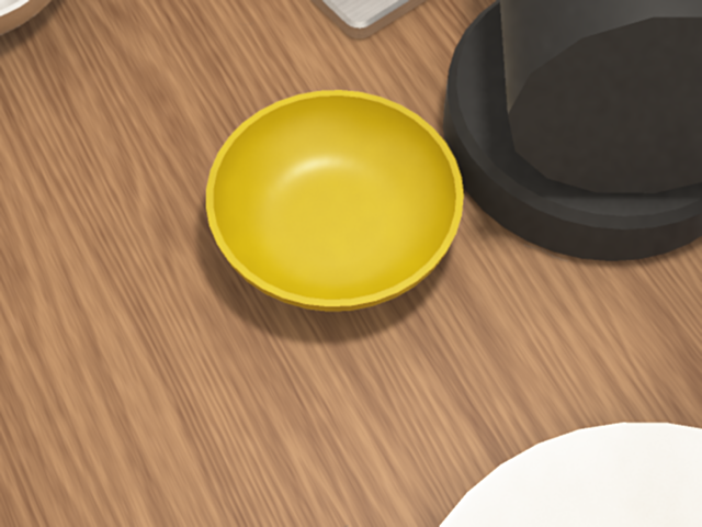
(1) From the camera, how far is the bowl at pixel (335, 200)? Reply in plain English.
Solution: Somewhere near 51.2 cm.
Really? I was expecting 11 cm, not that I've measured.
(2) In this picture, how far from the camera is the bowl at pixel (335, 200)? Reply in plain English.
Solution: Roughly 51.2 cm.
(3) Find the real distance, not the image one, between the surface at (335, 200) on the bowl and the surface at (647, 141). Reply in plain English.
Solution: They're about 14.4 cm apart.
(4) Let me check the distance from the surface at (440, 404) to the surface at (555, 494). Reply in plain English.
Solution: Estimated: 6.1 cm.
